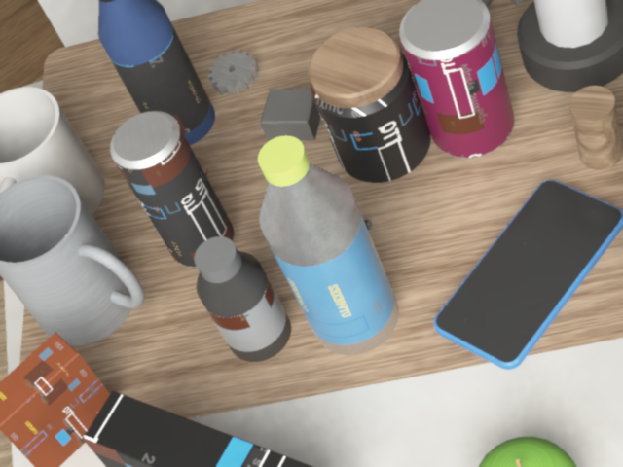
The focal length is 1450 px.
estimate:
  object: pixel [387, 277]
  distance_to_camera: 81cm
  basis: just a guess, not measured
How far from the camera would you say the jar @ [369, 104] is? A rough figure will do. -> Approximately 105cm.
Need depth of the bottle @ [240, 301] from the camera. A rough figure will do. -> 100cm.
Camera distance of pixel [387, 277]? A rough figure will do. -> Roughly 107cm from the viewpoint.
